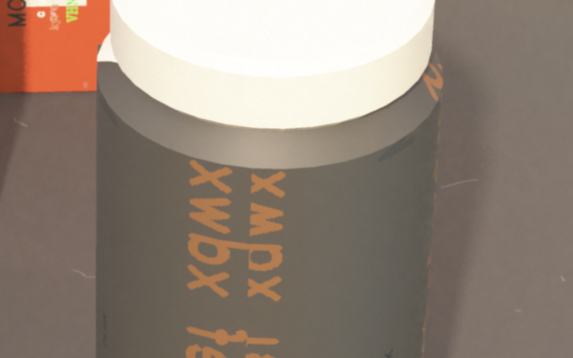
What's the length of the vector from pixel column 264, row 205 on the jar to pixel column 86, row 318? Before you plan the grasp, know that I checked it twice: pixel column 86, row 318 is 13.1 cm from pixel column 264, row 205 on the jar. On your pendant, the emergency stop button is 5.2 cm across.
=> 13.1 cm
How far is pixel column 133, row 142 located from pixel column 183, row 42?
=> 2.1 cm
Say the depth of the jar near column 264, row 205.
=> 53.6 cm
